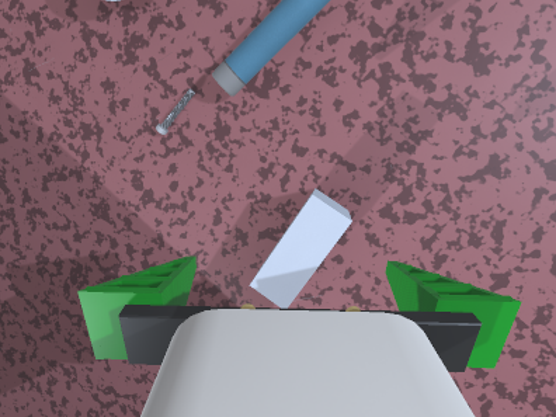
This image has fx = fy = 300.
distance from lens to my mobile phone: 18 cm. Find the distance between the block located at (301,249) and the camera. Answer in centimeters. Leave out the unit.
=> 16.5
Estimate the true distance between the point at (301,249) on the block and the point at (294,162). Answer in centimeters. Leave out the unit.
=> 5.9
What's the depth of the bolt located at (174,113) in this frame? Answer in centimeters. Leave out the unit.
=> 19.5
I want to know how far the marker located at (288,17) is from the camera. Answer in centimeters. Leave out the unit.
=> 16.2
